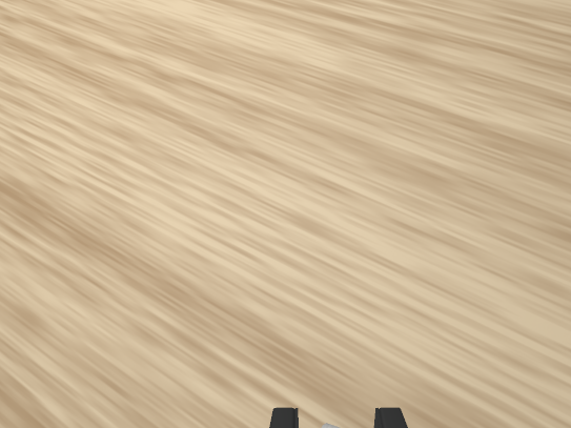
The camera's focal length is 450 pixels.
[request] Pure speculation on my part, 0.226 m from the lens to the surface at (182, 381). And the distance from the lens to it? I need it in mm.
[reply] 188 mm
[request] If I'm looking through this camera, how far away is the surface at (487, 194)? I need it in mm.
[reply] 190 mm
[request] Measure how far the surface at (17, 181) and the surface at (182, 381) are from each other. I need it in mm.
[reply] 150 mm
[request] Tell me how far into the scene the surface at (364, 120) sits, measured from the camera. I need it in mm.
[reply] 217 mm
